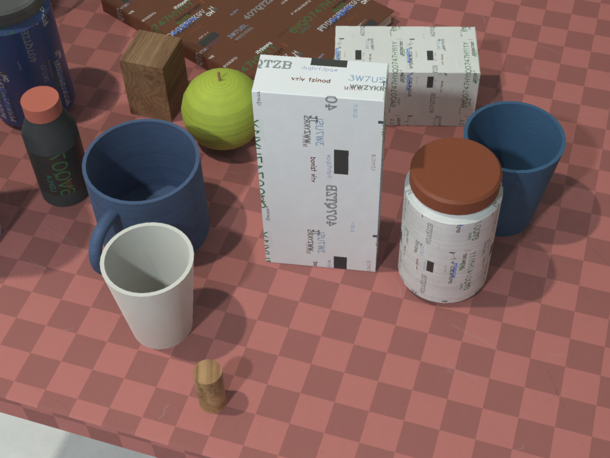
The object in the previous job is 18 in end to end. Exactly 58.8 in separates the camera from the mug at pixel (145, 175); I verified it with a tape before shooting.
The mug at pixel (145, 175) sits 58.8 in from the camera.
